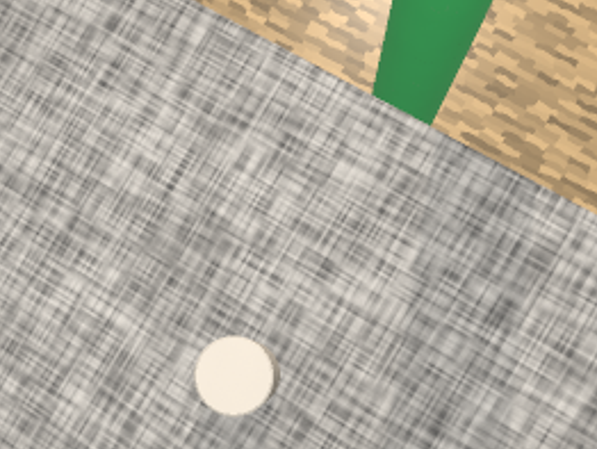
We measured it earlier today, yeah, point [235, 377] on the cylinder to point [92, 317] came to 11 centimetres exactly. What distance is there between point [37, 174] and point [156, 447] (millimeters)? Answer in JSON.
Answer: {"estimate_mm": 157}
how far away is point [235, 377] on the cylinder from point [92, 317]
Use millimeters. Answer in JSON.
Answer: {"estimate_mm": 110}
